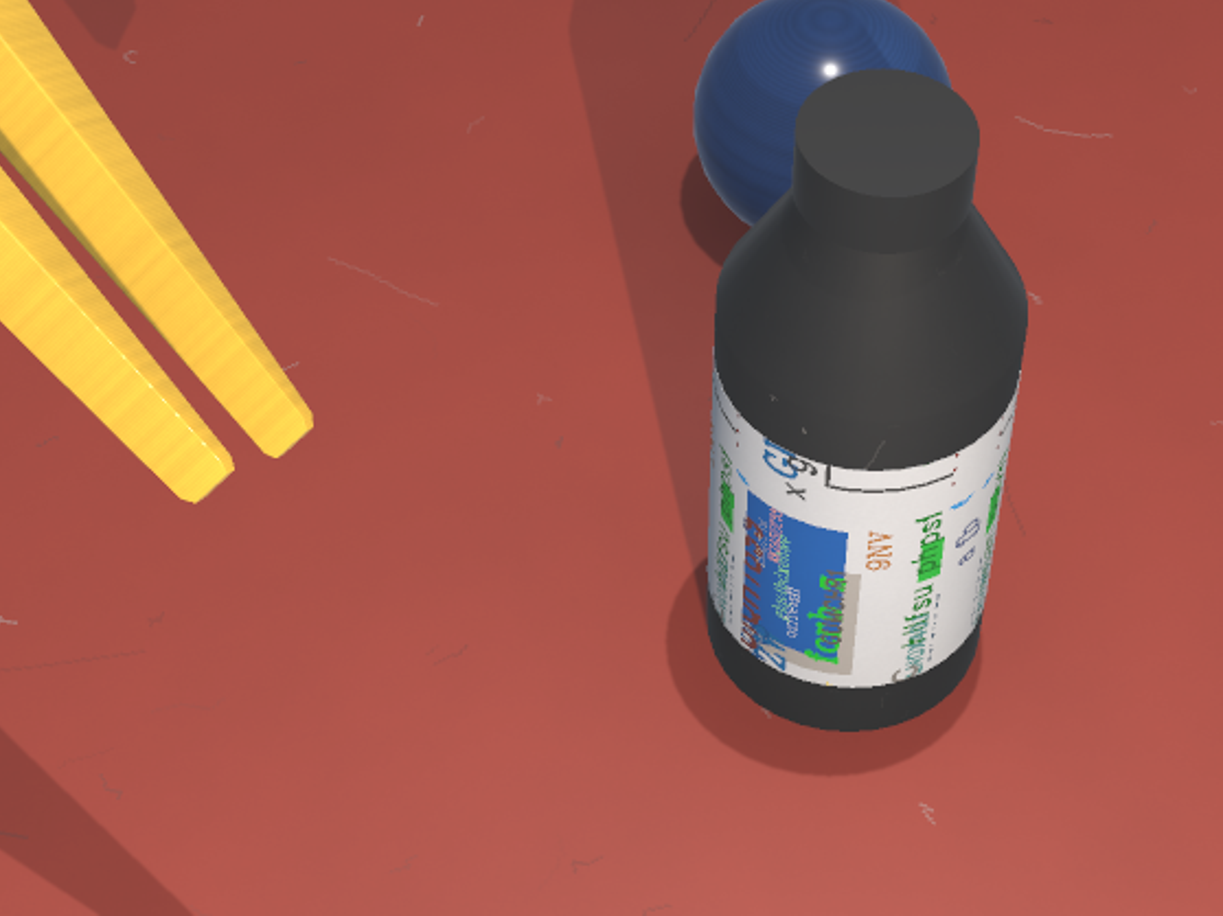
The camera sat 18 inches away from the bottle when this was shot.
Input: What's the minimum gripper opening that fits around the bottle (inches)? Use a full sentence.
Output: For the bottle, the width is 2 inches.
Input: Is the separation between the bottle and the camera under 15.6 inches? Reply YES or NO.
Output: NO.
